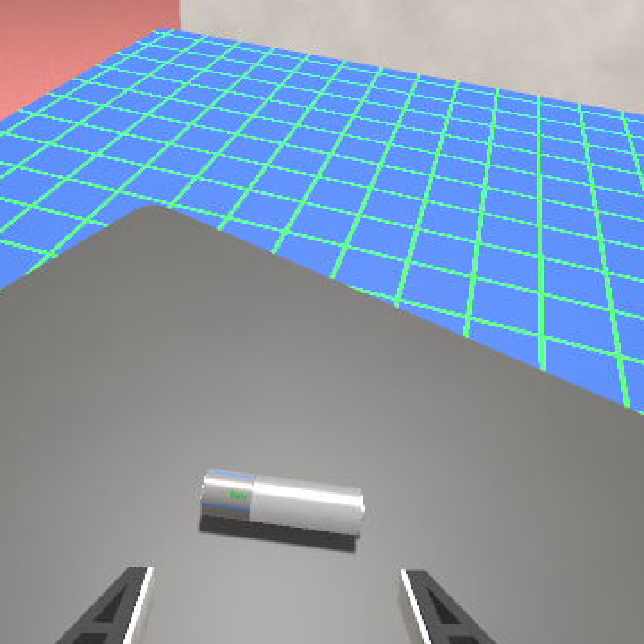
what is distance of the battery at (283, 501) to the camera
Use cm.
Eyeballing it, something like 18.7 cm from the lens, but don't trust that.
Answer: 18.5 cm
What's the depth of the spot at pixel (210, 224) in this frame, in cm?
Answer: 31.8 cm
